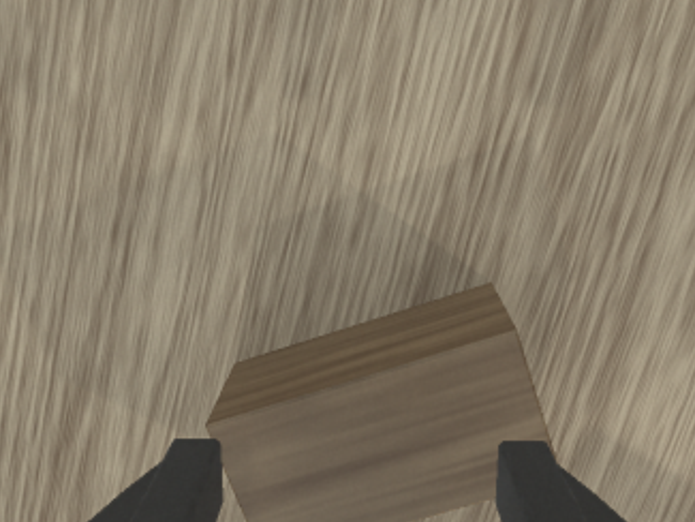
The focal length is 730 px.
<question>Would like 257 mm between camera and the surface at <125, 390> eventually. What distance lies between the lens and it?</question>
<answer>~194 mm</answer>
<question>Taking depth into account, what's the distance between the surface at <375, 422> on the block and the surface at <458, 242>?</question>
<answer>~51 mm</answer>
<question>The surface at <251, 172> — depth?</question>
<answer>~178 mm</answer>
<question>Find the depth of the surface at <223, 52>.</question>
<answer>~171 mm</answer>
